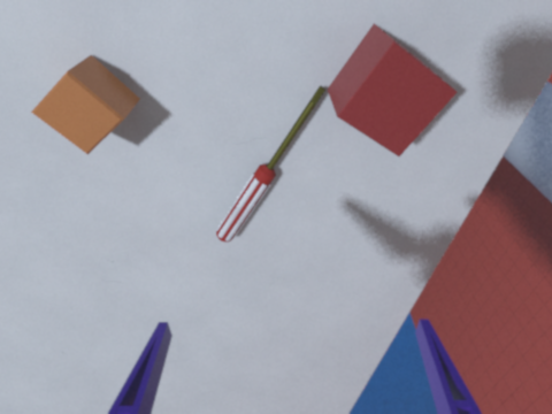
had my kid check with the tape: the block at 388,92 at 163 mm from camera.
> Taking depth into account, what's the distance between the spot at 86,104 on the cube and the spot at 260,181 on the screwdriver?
Straight line: 92 mm.
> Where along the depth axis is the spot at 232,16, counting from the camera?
The depth is 181 mm.
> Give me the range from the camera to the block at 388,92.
That's 163 mm.
